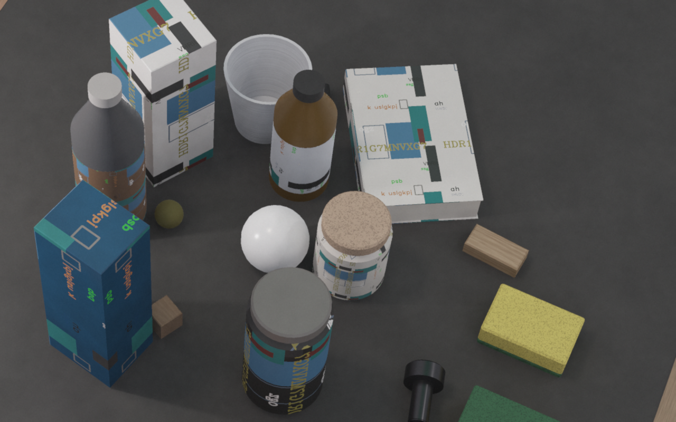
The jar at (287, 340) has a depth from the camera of 1.41 m.
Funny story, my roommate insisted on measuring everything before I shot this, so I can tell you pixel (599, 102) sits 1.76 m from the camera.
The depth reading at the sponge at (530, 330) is 1.57 m.
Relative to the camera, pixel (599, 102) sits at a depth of 1.76 m.
